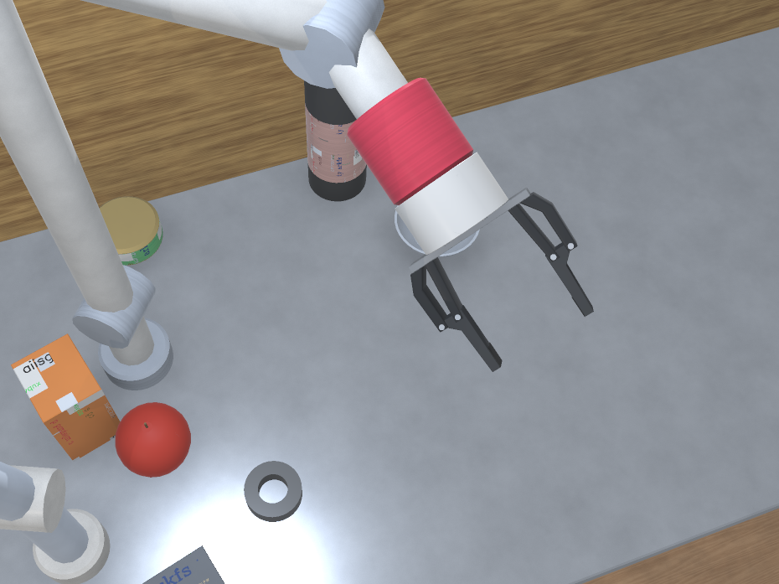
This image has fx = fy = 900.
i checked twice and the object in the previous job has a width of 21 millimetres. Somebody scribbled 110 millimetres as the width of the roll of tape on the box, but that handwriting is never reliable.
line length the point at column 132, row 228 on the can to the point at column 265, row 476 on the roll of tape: 354 millimetres
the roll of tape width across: 62 millimetres
